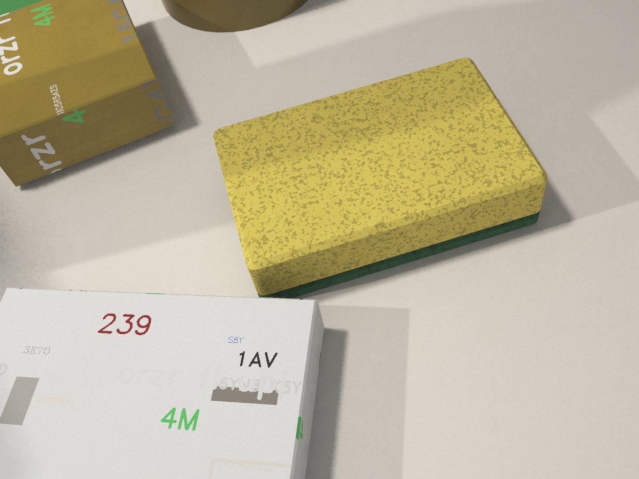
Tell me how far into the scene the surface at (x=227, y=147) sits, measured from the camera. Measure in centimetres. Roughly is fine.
Around 26cm
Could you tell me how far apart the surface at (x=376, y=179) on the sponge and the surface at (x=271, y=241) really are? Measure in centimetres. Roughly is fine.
Around 4cm
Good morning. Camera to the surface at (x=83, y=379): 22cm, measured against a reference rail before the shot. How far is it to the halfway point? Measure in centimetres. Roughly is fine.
11cm
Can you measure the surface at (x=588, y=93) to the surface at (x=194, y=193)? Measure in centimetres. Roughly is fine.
Around 18cm
